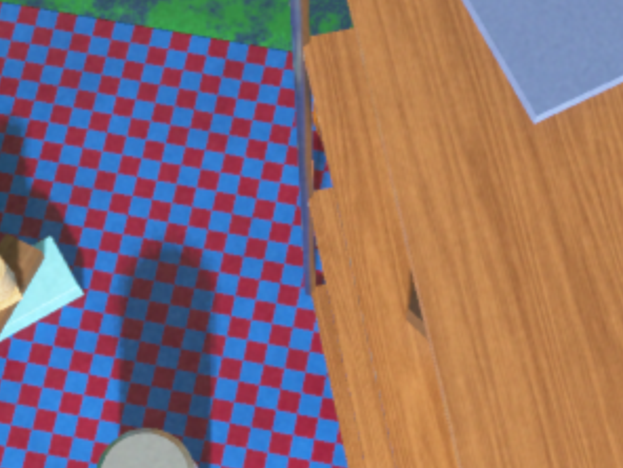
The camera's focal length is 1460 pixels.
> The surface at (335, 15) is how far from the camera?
That's 86.4 inches.
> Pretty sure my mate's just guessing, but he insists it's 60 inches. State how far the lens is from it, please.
86.4 inches.
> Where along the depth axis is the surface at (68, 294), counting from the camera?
Estimated at 43.4 inches.
